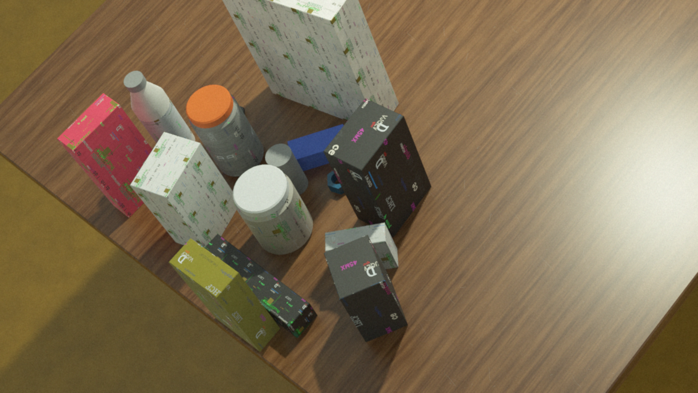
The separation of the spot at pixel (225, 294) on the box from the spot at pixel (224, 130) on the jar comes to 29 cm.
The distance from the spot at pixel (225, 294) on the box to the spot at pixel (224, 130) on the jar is 29 cm.
